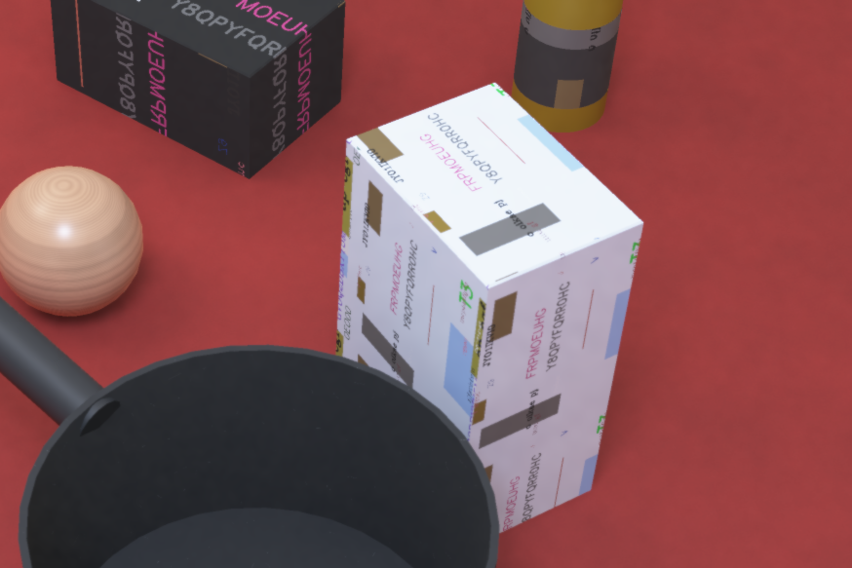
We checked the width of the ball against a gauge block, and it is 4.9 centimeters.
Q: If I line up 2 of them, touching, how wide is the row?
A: That would be 9.8 centimeters.
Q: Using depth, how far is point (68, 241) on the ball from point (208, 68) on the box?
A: It comes to 10 centimeters.
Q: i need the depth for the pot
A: 62.1 centimeters.
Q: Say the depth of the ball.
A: 65.6 centimeters.
